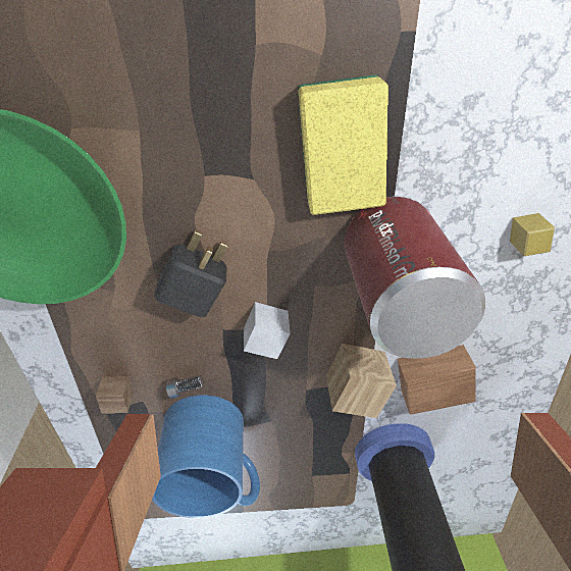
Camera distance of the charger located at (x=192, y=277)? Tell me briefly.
Somewhere near 358 mm.
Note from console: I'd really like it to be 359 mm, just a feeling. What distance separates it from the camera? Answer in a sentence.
Its depth is about 358 mm.
